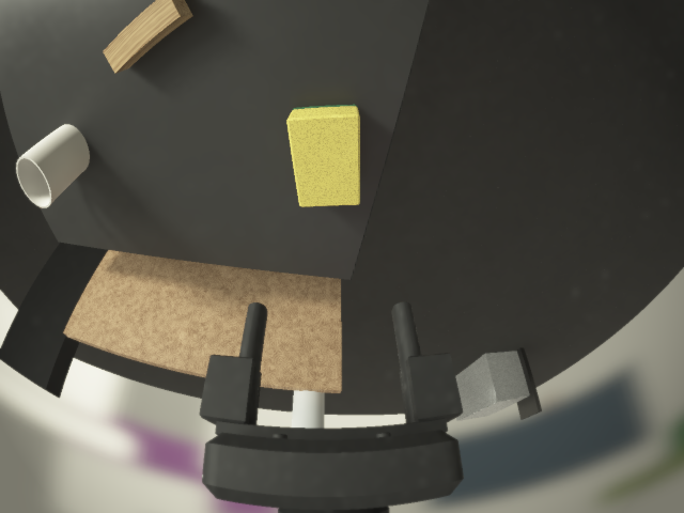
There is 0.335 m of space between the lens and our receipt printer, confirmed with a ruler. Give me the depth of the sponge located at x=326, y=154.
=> 0.251 m
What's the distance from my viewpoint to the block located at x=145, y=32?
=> 0.151 m
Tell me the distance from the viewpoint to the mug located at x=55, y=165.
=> 0.194 m
